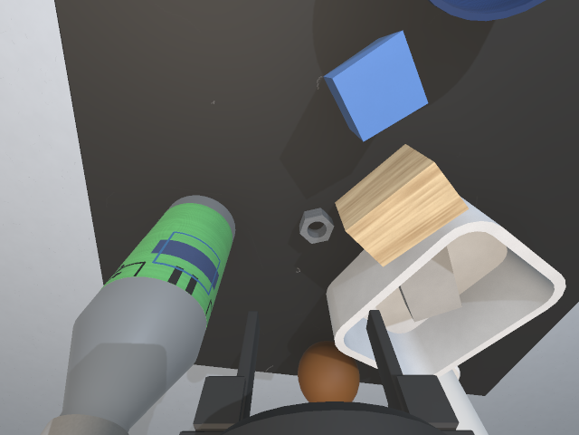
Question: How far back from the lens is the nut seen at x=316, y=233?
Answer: around 23.7 centimetres

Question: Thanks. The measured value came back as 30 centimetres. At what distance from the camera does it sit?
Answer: 30 centimetres

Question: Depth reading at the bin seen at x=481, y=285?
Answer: around 33.5 centimetres

